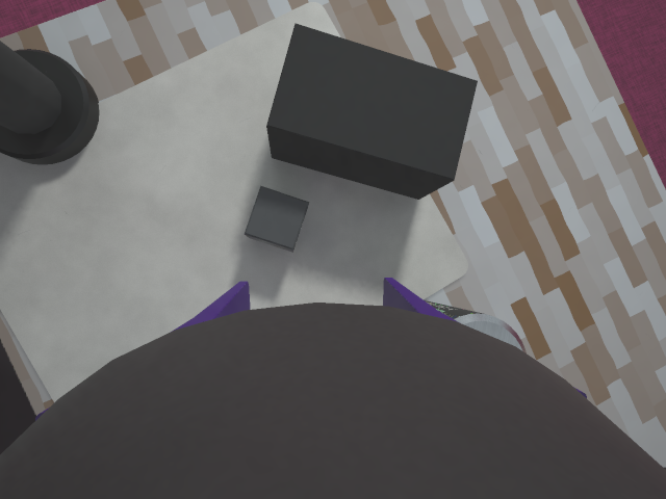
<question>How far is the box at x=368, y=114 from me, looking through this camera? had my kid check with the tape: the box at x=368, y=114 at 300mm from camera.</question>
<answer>That's 300mm.</answer>
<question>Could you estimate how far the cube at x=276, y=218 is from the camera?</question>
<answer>It's 331mm away.</answer>
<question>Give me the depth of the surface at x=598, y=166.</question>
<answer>Depth: 415mm.</answer>
